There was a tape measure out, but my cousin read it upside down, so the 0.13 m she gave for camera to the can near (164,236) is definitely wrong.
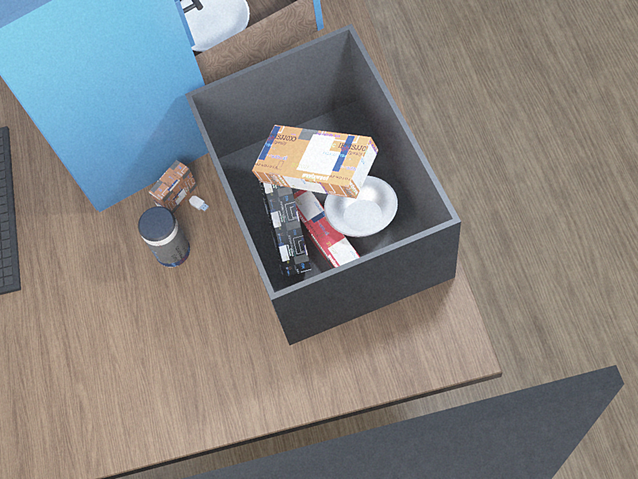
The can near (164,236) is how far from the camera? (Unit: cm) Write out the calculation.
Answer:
Real span ≈ 6.4 cm
Opposite edges: (147, 246), (180, 227)
Span in the image = √((180 − 147)² + (246 − 227)²) = 38 px
Focal length ≈ 910 px
Depth = focal length × real span / span in the image = 910 × 6.4 / 38 = 153.3 cm
